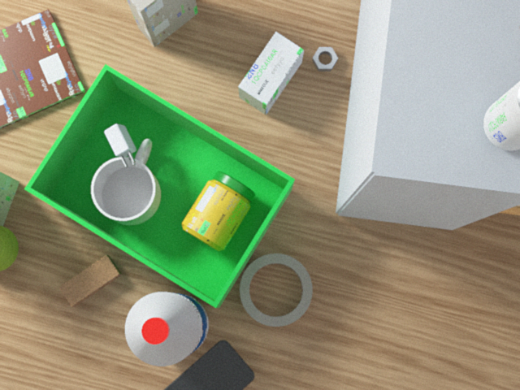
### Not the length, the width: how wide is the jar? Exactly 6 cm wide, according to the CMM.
6 cm

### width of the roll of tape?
9 cm

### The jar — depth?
115.5 cm

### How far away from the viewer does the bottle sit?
93.1 cm

